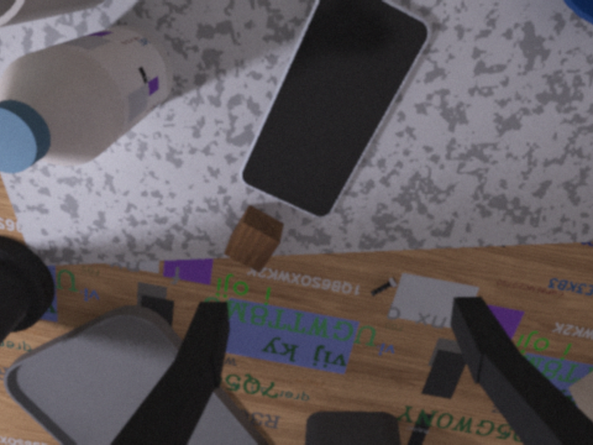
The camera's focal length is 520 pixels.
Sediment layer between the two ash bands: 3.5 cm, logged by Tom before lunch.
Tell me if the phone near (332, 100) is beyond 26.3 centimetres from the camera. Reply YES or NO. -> YES
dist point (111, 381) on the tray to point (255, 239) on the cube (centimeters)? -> Just about 23.4 centimetres.
